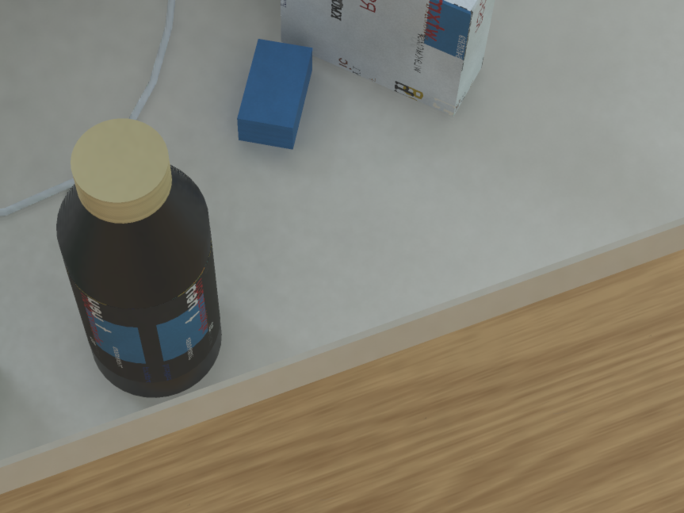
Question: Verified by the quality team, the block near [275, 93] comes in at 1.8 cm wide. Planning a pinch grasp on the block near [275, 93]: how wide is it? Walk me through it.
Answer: Physical span = 1.8 cm, as given
No estimate is needed, so the answer is 1.8 cm.
